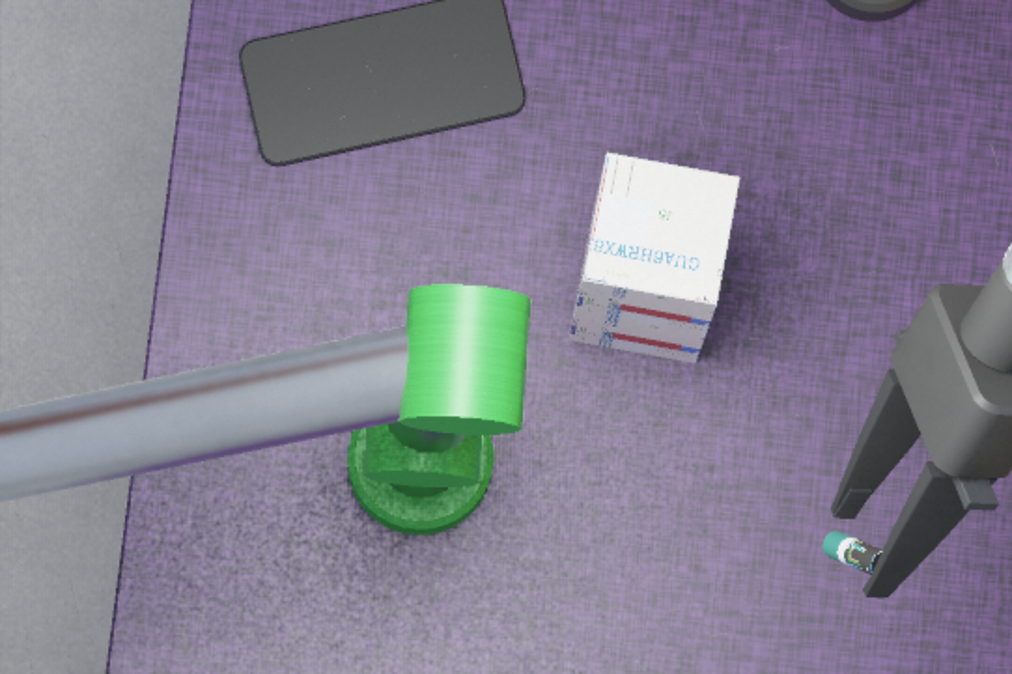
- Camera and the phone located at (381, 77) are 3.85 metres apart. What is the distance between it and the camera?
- 3.85 metres.
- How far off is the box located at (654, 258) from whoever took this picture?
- 3.64 metres.
